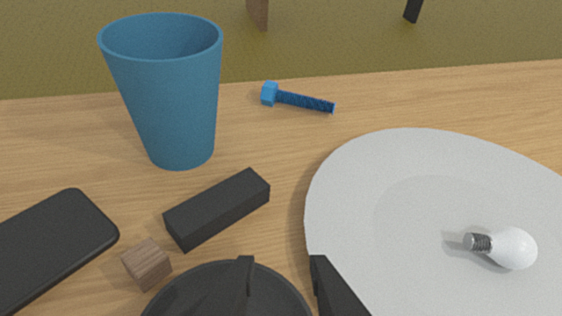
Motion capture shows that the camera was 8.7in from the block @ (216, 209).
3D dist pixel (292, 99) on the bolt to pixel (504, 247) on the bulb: 8.4in
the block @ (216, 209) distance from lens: 8.7in
